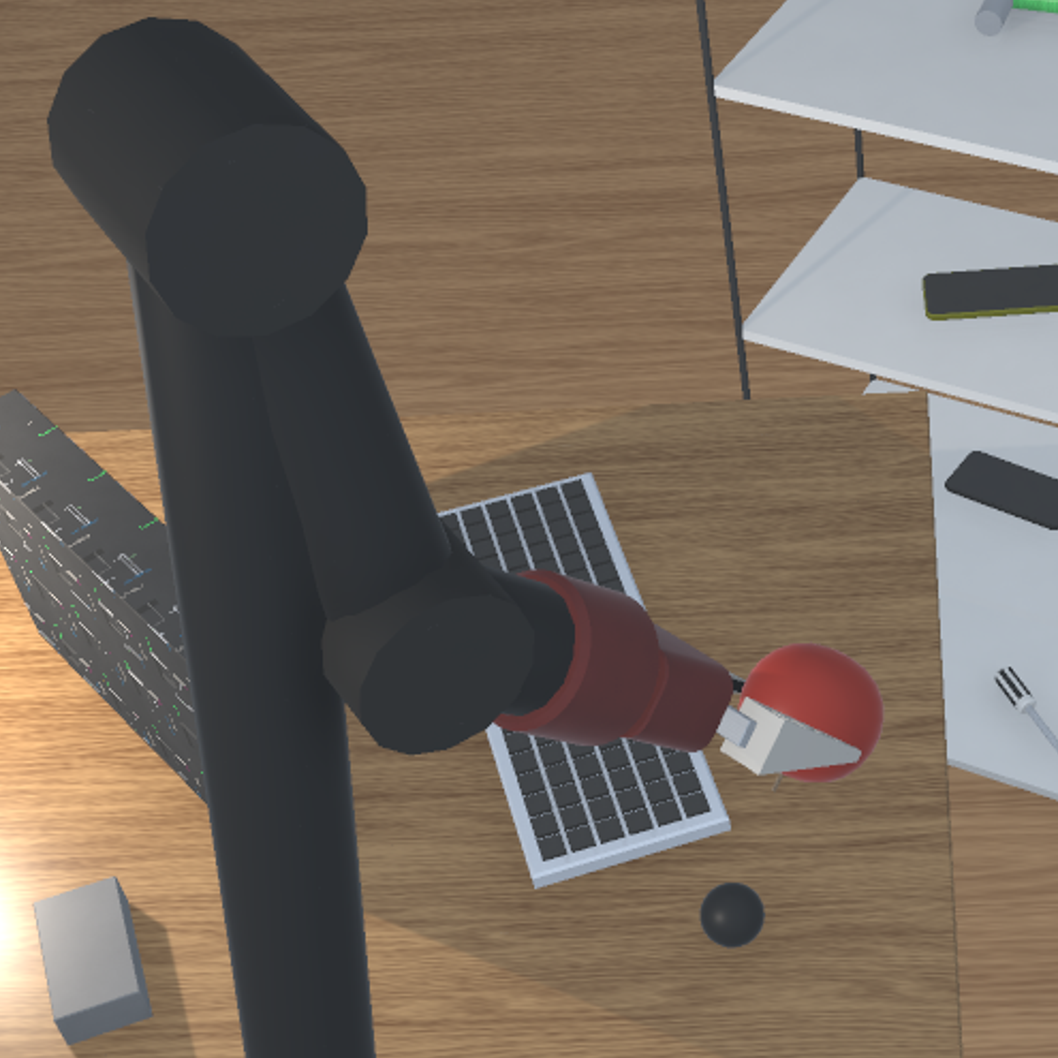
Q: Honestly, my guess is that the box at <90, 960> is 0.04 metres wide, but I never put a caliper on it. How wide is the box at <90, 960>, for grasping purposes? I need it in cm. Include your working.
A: Depth ≈ 134.3 cm
Endpoints: (45, 970), (137, 950)
Apparent span = √((137 − 45)² + (970 − 950)²) = 94 px
Focal length ≈ 2210 px
Real span = depth × apparent span / focal length = 134.3 × 94 / 2210 = 5.7 cm
